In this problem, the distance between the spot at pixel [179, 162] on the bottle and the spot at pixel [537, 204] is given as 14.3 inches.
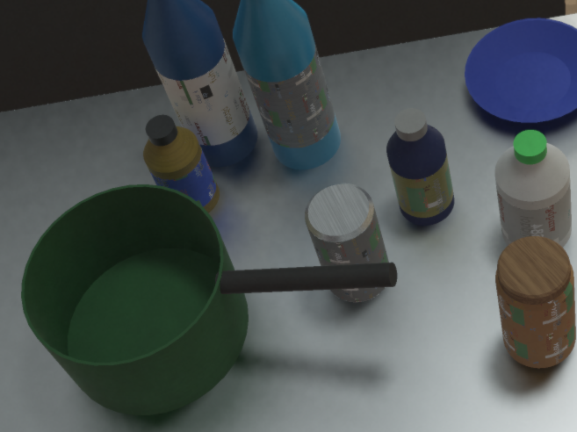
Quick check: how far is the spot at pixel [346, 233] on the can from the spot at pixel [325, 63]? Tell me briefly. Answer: It comes to 13.3 inches.
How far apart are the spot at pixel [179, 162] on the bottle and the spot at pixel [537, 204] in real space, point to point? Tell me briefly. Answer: Based on your figure, 14.3 inches.
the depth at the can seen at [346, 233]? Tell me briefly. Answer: The depth is 45.5 inches.
